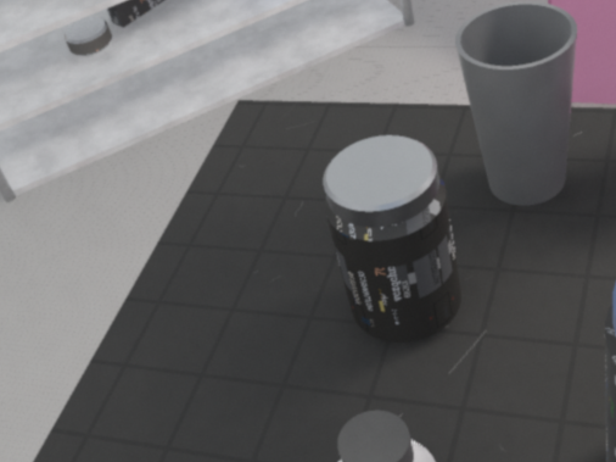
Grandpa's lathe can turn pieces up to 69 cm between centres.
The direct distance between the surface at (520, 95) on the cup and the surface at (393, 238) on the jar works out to 12.3 cm.
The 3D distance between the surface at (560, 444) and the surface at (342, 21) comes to 167 cm.
